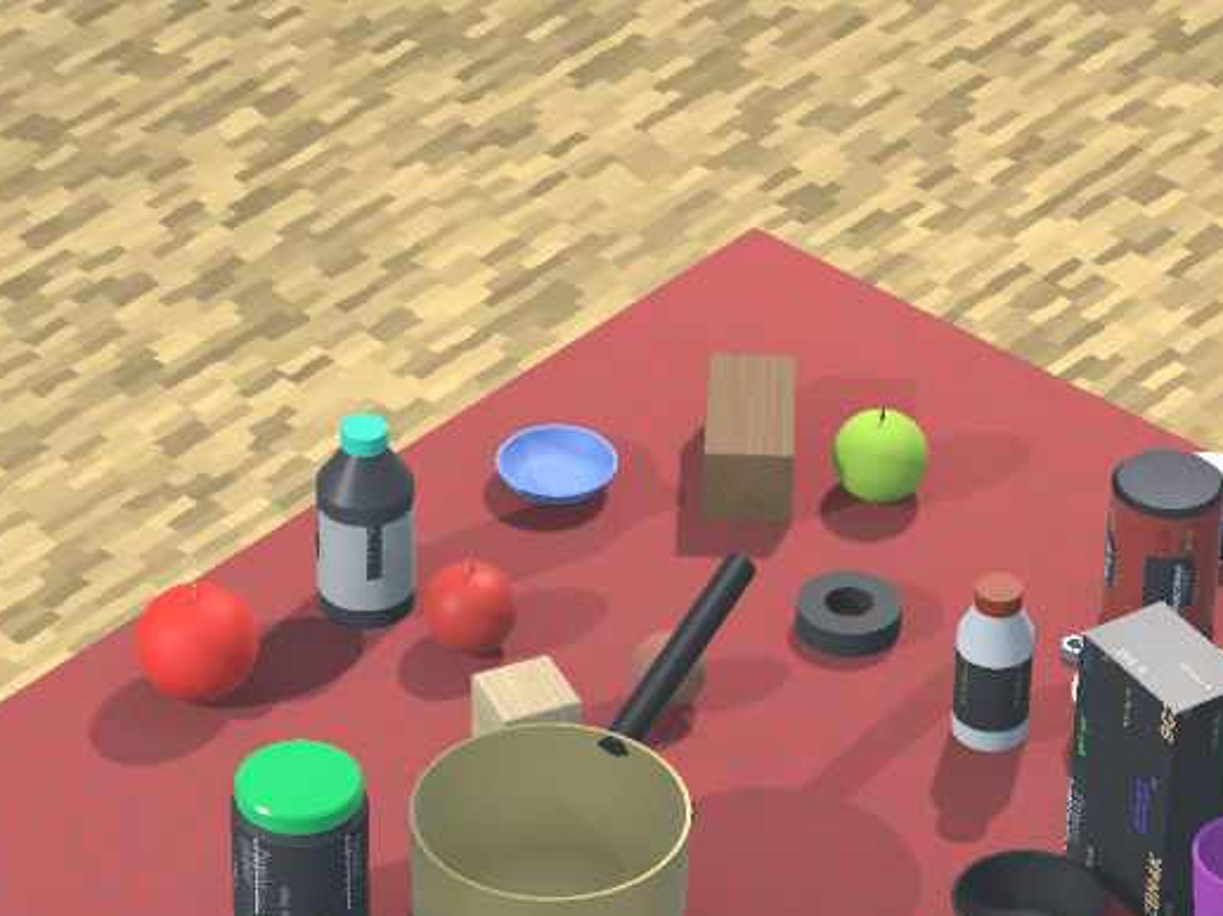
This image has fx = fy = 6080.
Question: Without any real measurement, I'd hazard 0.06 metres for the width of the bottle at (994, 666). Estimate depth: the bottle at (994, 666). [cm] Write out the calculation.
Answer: Physical size: about 4.7 cm
Endpoints: (955, 659), (1031, 664)
Size in pixels = sqrt((1031 - 955)^2 + (664 - 659)^2) = 76 px
Depth = focal length * physical size / size in pixels = 6080 * 4.7 / 76 = 376.0 cm
